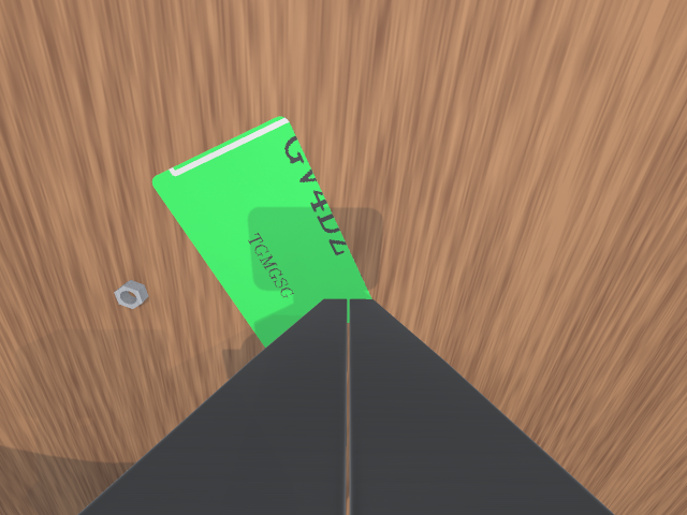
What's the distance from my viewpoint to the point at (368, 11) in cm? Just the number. 10
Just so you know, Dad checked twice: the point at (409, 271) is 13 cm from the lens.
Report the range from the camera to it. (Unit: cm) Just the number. 13
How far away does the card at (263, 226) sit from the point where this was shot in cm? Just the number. 12
